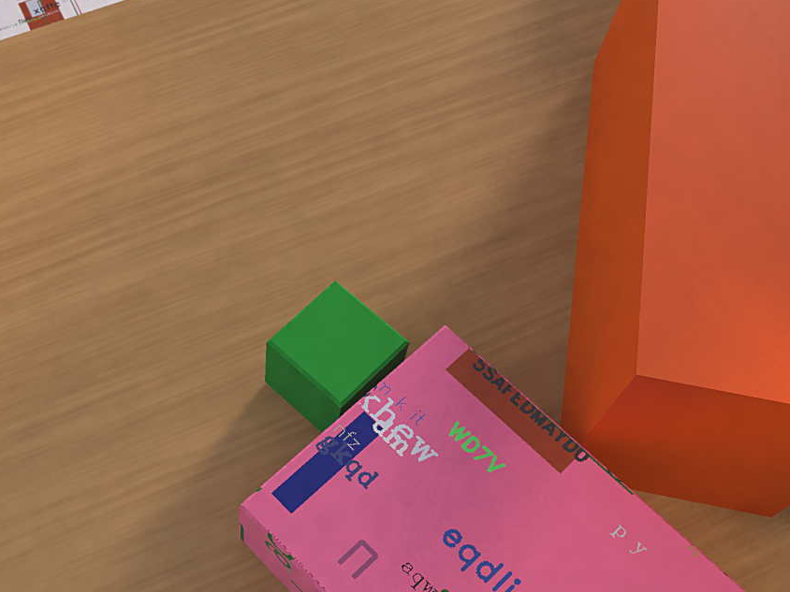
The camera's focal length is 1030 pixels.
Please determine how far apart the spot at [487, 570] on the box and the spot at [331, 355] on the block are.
0.065 meters
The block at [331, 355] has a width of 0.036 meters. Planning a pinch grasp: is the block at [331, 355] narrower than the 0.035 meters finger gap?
no
